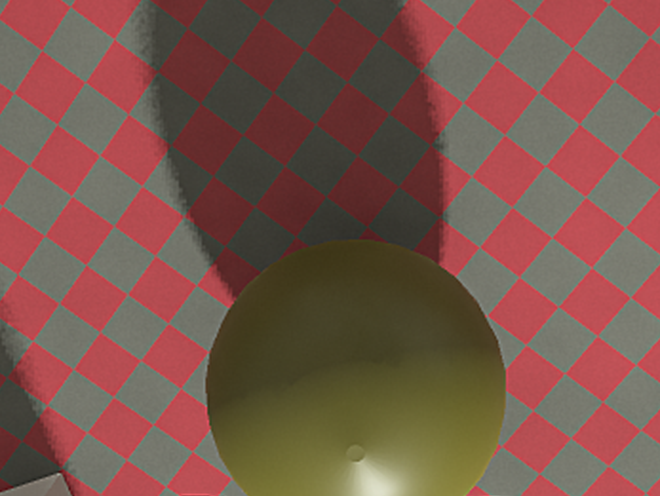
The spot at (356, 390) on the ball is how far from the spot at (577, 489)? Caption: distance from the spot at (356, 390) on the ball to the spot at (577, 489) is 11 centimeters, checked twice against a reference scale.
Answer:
11 centimeters.
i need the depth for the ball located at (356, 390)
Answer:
About 18 centimeters.
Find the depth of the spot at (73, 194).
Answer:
About 24 centimeters.
